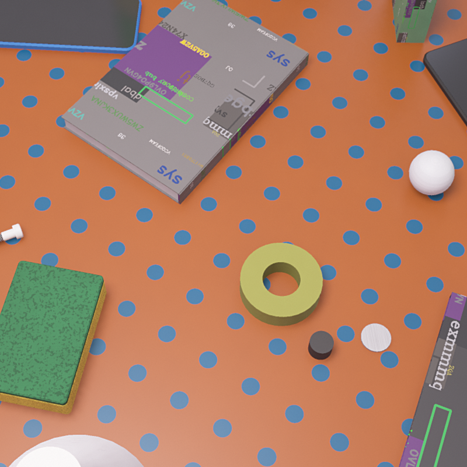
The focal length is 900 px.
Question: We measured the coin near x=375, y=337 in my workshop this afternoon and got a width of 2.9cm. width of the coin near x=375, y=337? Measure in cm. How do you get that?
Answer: Real size = 2.9 cm (as stated)
No estimate is needed, so the answer is 2.9 cm.
